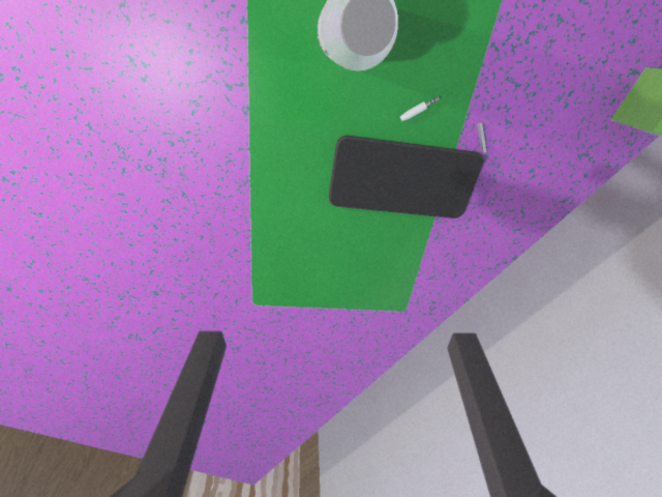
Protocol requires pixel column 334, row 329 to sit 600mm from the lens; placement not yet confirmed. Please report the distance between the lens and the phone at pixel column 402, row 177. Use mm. approx. 349mm
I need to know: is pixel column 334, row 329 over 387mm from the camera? yes
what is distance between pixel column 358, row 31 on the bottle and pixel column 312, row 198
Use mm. approx. 194mm
